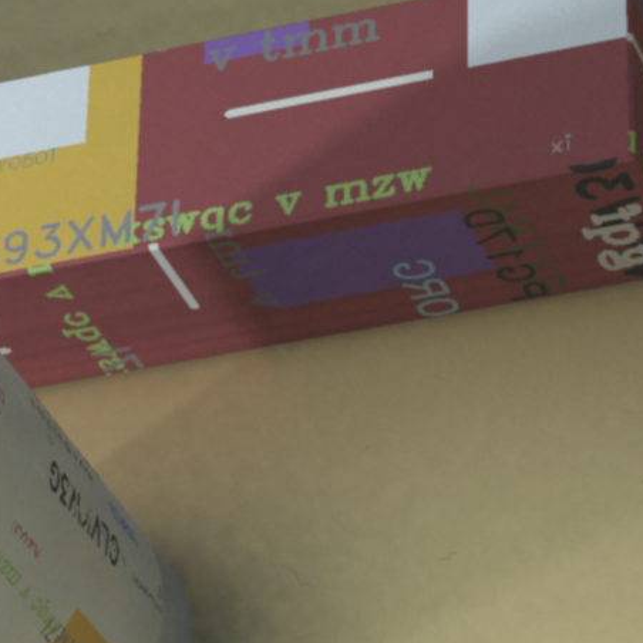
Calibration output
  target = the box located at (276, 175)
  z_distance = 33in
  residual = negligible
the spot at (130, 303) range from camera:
34in
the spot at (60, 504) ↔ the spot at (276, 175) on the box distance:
3in
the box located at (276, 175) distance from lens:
33in
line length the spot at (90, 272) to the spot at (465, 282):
3in
